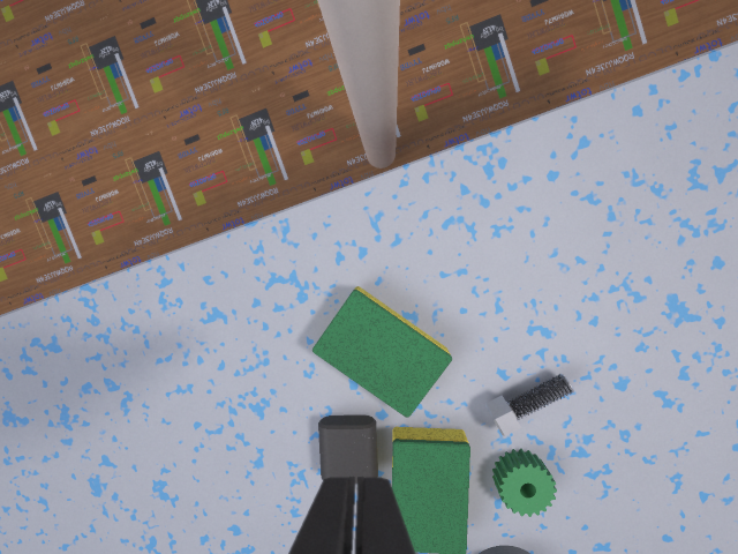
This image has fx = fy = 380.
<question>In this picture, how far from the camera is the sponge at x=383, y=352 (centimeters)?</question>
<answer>Approximately 27 centimeters.</answer>
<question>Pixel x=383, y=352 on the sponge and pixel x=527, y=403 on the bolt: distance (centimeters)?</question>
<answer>Approximately 11.2 centimeters.</answer>
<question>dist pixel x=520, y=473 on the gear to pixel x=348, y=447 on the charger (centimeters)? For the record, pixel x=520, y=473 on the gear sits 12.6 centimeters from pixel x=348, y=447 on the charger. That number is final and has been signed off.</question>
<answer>12.6 centimeters.</answer>
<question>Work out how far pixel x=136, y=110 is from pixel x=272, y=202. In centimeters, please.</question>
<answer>Approximately 51.5 centimeters.</answer>
